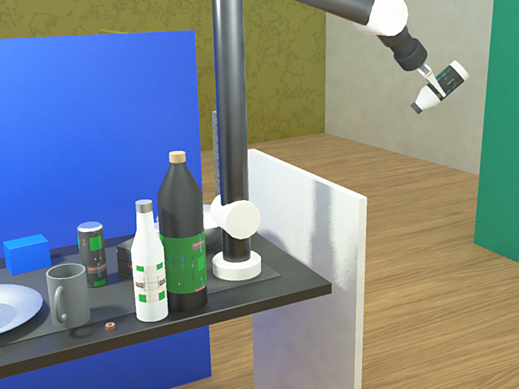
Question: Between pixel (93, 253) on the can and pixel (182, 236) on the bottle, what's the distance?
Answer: Approximately 25 centimetres.

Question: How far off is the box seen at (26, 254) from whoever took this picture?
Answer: Its depth is about 146 centimetres.

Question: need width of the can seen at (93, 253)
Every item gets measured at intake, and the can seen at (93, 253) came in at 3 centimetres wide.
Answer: 3 centimetres

